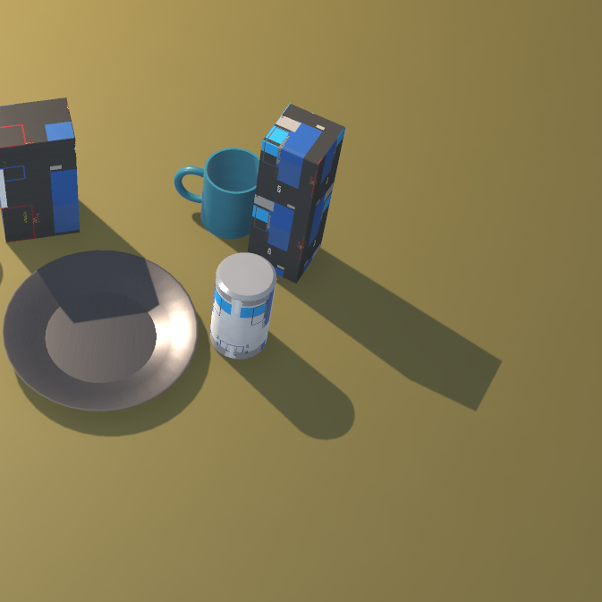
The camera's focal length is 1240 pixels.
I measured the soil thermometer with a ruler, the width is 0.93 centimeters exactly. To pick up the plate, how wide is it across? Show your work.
Depth ≈ 142.6 cm
Edge pixels: (3, 330), (198, 330)
Span in the image = 198 - 3 = 195 px
Physical span = depth * span in the image / focal length = 142.6 * 195 / 1240 = 22.4 cm
